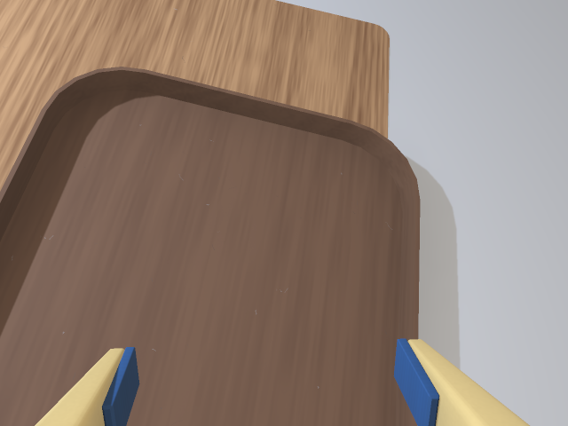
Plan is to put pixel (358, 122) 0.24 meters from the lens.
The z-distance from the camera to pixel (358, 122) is 0.308 meters.
